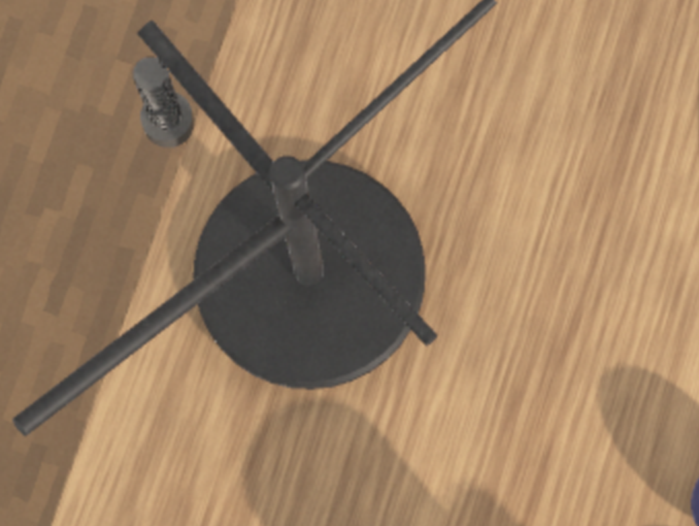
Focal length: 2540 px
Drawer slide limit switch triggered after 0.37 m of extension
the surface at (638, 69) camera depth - 1.59 m.
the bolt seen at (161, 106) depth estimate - 1.46 m.
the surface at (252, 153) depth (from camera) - 1.37 m.
